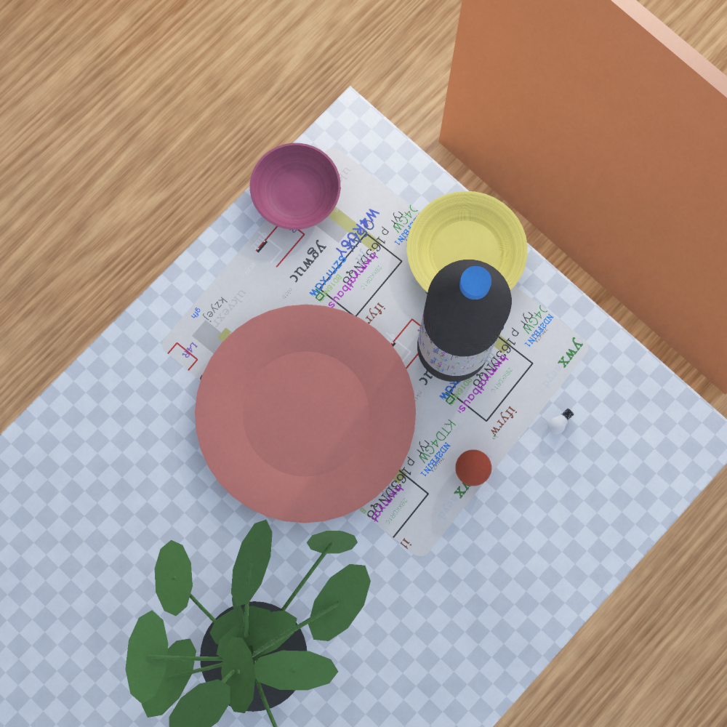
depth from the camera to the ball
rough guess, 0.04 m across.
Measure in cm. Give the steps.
Actual size ~ 4.2 cm
Edges: (457, 459), (489, 475)
Size in the image = sqrt((489 - 457)**2 + (475 - 459)**2) = 36 px
Focal length ~ 1250 px
Distance from the camera = focal length * actual size / size in the image = 1250 * 4.2 / 36 = 145.8 cm
